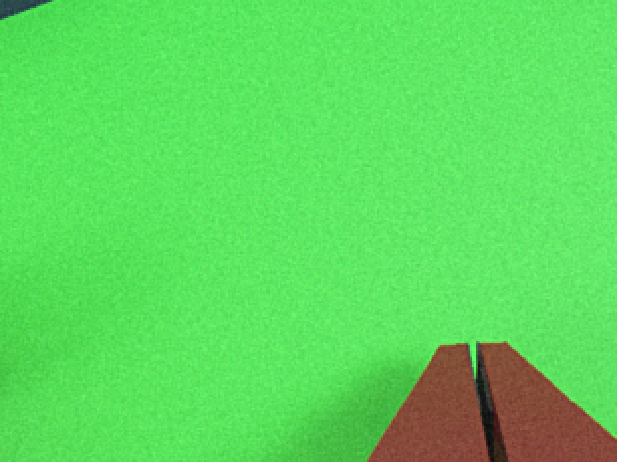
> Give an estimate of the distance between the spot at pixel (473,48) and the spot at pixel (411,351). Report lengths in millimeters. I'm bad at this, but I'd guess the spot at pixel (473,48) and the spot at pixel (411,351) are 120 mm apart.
63 mm.
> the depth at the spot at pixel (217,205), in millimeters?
142 mm.
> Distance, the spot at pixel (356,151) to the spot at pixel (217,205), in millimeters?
29 mm.
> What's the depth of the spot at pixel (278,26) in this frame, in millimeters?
146 mm.
